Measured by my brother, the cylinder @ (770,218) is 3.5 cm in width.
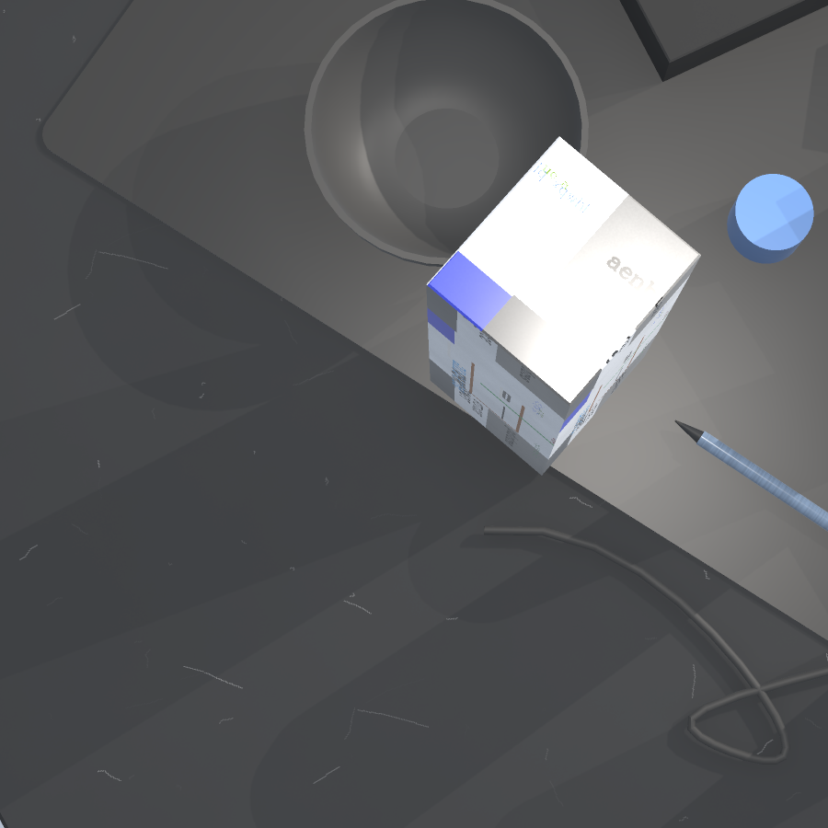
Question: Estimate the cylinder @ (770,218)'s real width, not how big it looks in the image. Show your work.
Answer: Actual size ~ 3.5 cm (as stated)
Answer: 3.5 cm
